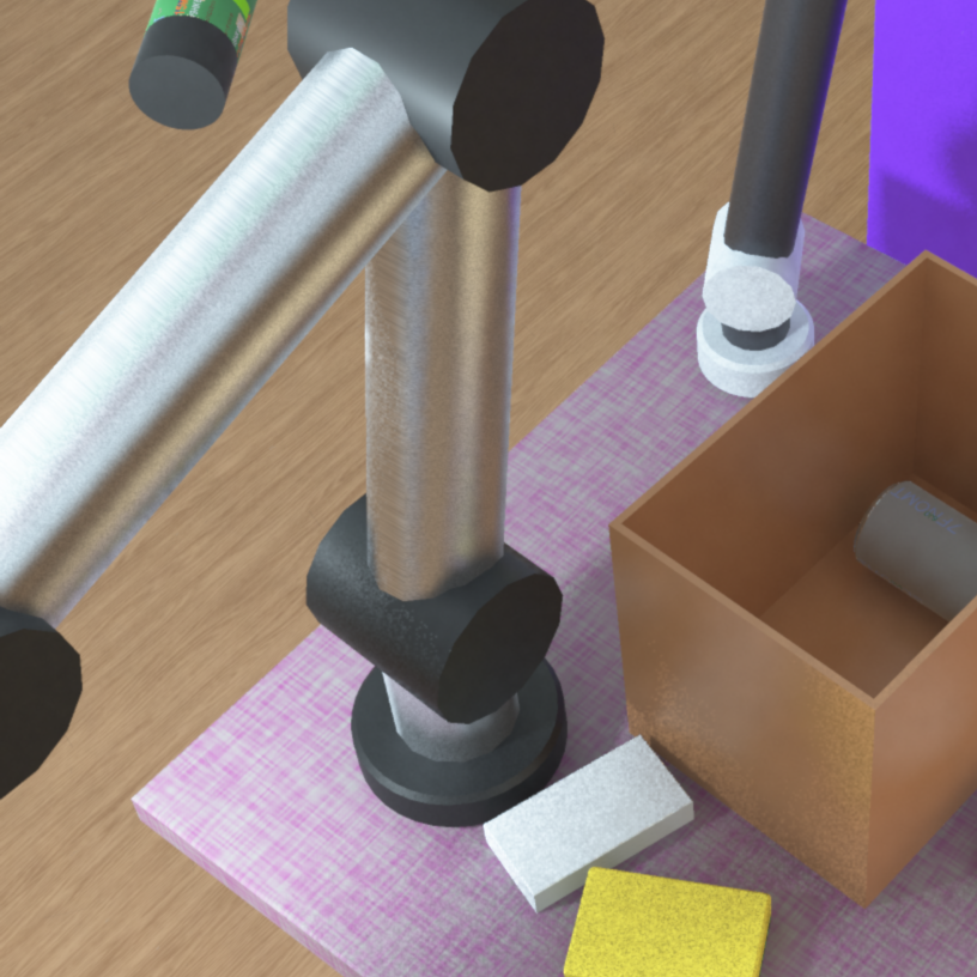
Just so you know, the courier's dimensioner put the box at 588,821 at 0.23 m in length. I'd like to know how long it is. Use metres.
0.23 m.
